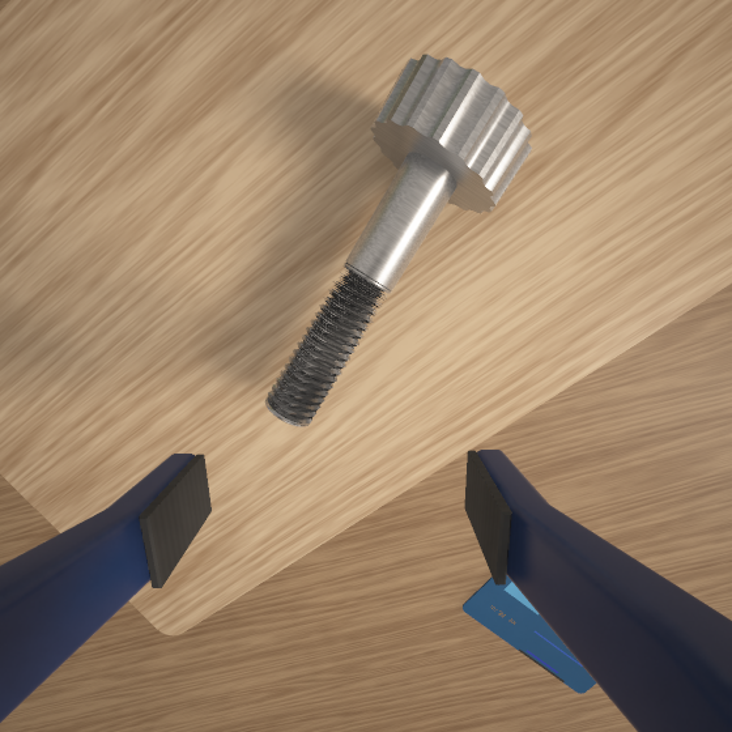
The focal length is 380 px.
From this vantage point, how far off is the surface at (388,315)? 15.9 cm
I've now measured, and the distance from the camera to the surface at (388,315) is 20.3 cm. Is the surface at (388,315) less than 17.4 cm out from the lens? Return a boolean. False
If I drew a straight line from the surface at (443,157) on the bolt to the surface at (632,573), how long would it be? 13.7 cm
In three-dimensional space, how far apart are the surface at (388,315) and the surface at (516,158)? 9.1 cm
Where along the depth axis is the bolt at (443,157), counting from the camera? 13.9 cm
